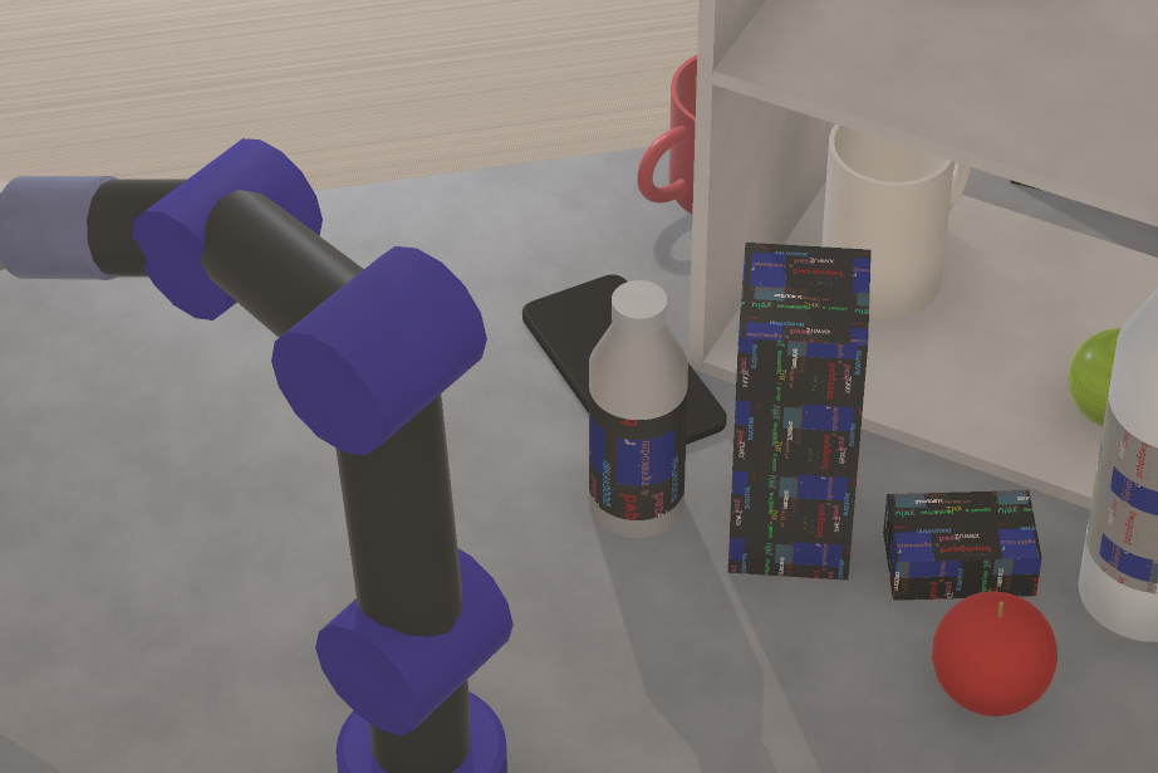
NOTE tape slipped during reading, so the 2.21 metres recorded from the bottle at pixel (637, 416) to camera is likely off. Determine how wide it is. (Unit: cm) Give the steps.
Depth: about 172.2 cm
Endpoints: (589, 409), (686, 409)
Size in pixels = 686 - 589 = 97 px
Focal length: about 3130 px
Physical size = depth * size in pixels / focal length = 172.2 * 97 / 3130 = 5.3 cm
